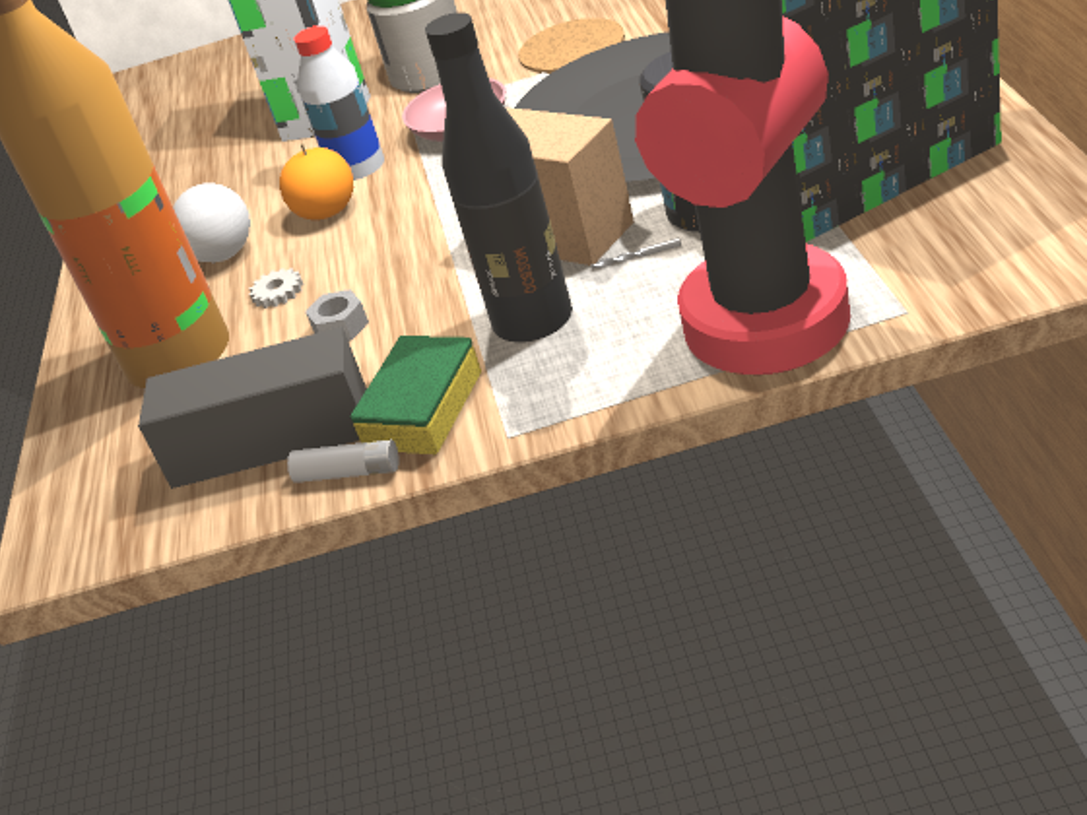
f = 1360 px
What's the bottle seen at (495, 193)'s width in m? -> Roughly 0.059 meters
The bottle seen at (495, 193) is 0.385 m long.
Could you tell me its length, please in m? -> 0.385 meters
